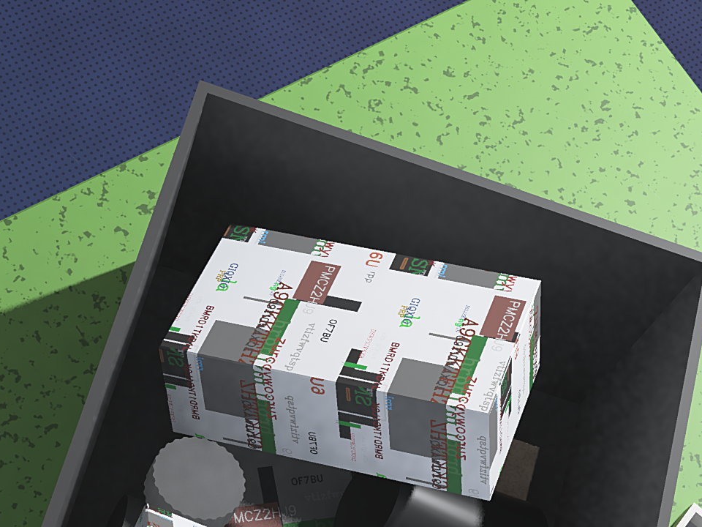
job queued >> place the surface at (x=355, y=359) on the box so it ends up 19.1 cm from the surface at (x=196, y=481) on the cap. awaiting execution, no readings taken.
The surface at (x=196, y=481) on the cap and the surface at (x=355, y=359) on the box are 11.3 cm apart.
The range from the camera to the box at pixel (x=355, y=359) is 95.9 cm.
